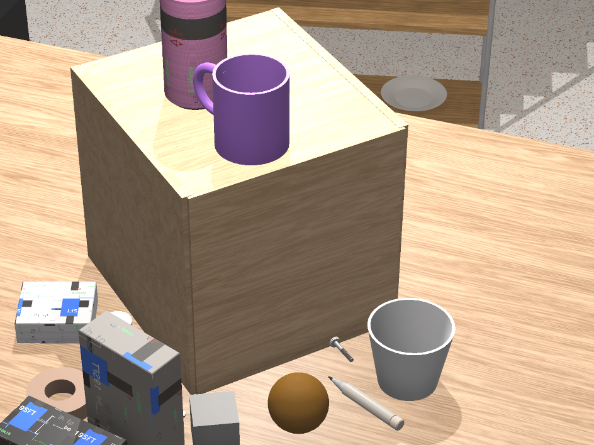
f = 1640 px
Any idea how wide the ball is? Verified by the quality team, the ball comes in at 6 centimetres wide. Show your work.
Physical span = 6.0 cm, as given
Answer: 6.0 cm
